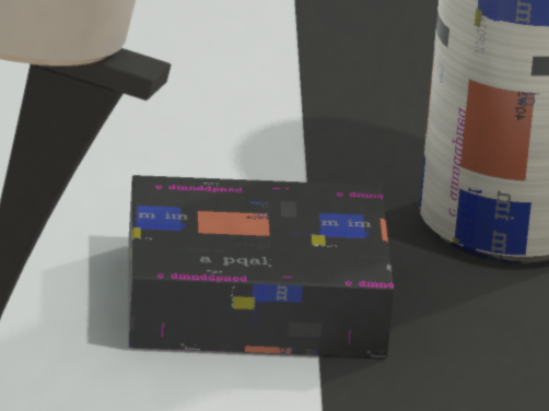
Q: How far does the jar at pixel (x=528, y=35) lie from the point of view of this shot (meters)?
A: 1.34 metres
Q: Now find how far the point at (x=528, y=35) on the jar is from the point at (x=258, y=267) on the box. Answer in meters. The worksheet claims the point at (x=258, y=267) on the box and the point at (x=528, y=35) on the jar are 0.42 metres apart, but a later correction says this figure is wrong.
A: 0.12 metres
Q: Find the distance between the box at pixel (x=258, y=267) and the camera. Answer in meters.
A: 1.32 metres
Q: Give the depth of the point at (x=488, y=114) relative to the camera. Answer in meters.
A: 1.36 metres
